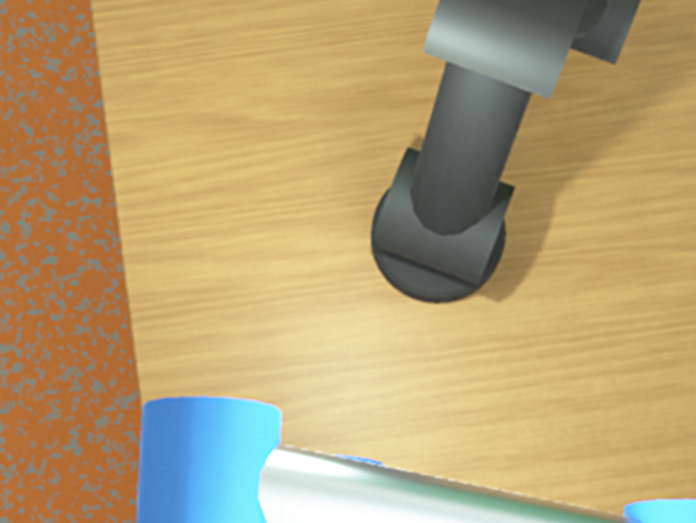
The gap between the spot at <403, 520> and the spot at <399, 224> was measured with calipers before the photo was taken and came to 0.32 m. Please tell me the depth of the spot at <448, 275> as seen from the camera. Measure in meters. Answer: roughly 1.55 m
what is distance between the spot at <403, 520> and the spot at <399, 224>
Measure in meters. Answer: 0.32 m
